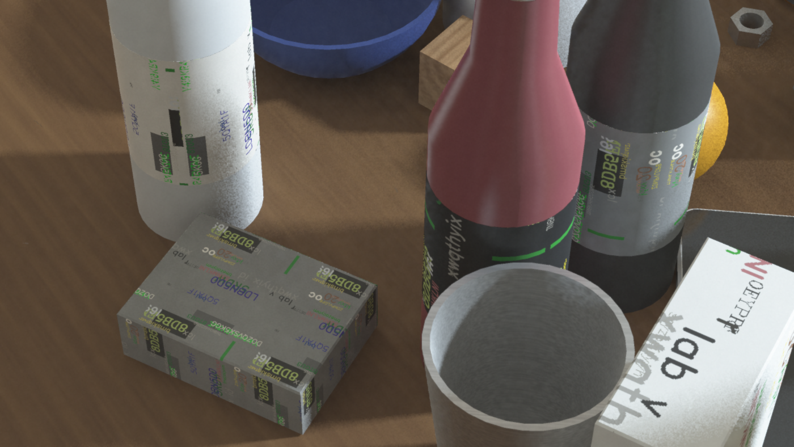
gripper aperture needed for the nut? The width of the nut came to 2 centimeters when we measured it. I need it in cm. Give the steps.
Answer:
Actual size = 2.0 cm (given)
So the width is 2.0 cm.
